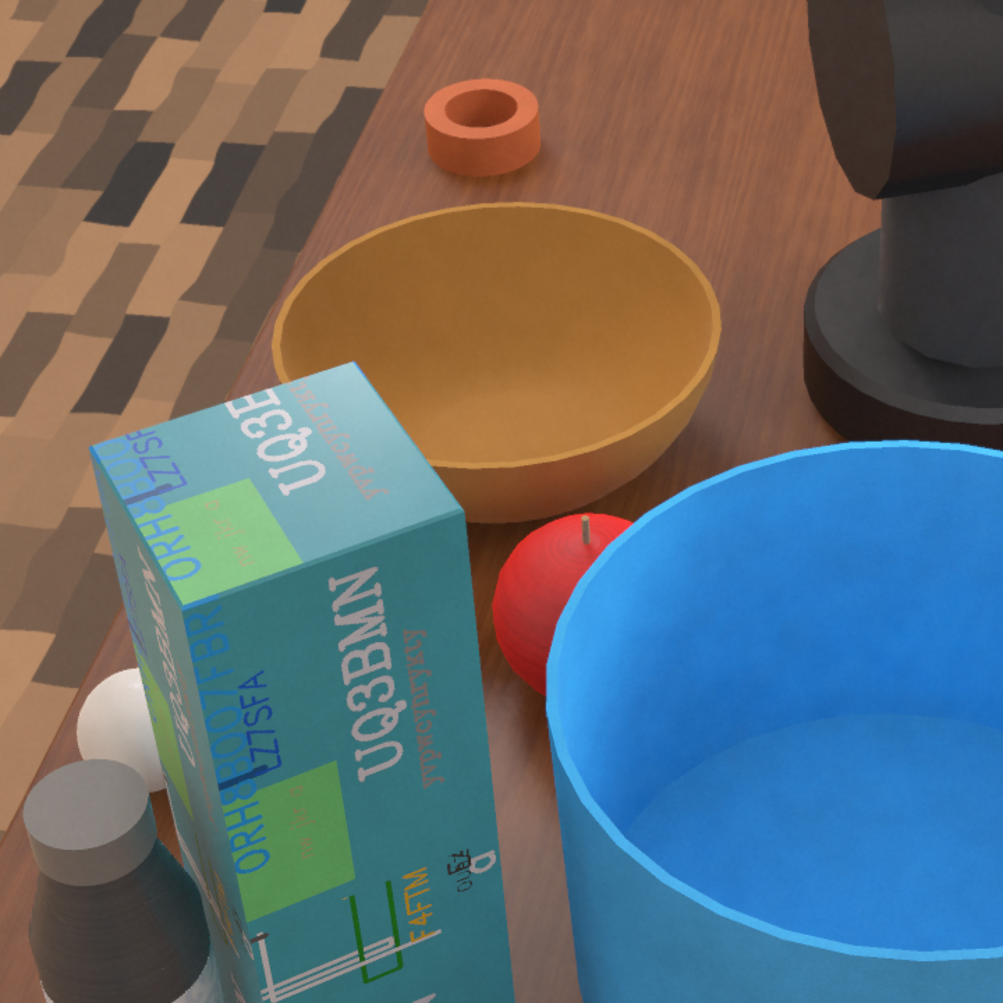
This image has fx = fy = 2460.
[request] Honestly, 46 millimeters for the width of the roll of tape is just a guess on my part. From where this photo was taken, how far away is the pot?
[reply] 804 millimeters
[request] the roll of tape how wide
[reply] 48 millimeters
